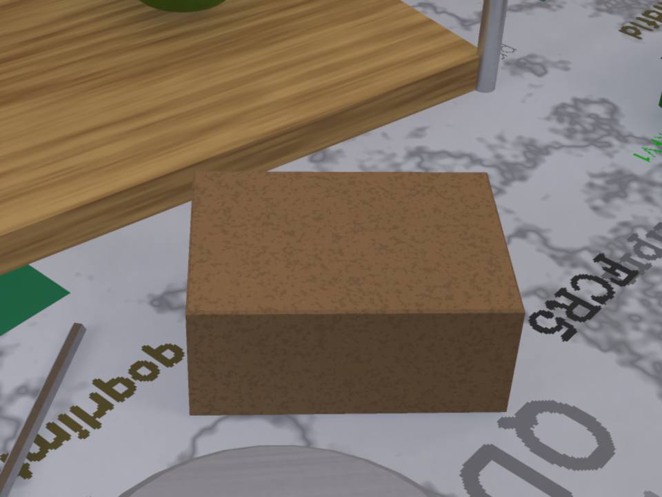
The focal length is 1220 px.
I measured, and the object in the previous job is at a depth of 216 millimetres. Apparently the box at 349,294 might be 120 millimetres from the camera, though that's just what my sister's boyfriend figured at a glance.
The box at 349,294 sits 347 millimetres from the camera.
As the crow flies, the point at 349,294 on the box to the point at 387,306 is 12 millimetres.
